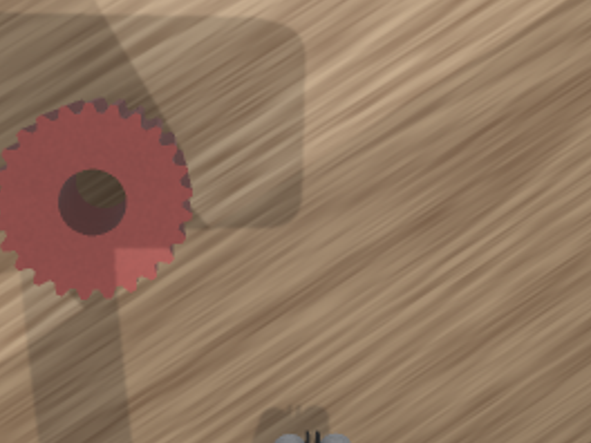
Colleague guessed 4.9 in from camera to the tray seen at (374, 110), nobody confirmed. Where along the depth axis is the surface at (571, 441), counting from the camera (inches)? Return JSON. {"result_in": 6.3}
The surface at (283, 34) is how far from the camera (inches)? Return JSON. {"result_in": 5.4}
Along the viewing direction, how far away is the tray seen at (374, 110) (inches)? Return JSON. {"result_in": 5.6}
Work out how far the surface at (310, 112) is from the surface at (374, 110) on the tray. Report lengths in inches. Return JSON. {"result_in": 0.5}
